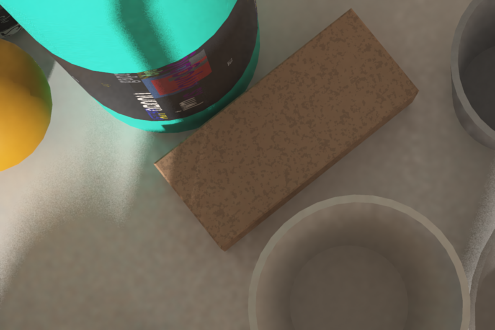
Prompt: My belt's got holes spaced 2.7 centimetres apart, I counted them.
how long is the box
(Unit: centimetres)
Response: 11.2 centimetres

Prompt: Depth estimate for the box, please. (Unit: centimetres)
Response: 54.9 centimetres

